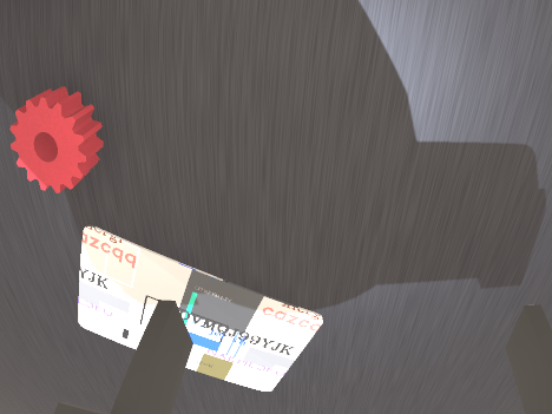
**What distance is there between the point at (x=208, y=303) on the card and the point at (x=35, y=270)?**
3 inches

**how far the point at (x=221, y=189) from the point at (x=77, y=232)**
2 inches

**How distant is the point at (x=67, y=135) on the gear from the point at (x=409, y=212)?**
4 inches

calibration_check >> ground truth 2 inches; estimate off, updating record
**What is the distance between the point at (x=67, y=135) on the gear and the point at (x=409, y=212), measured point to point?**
2 inches

